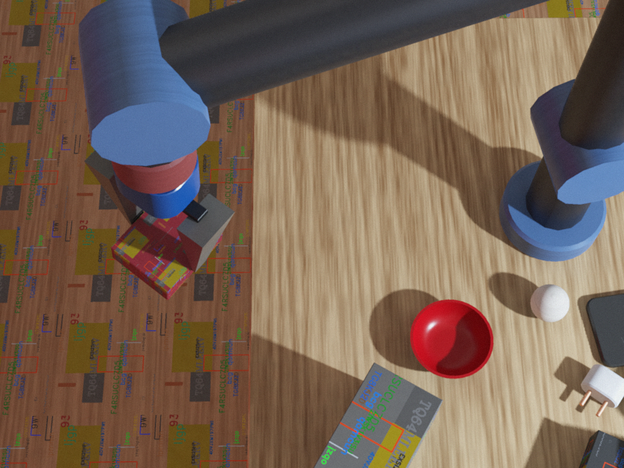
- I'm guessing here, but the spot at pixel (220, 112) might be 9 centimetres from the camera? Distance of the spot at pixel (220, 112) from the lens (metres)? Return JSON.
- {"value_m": 1.906}
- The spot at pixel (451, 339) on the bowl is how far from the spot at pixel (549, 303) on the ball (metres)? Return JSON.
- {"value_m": 0.108}
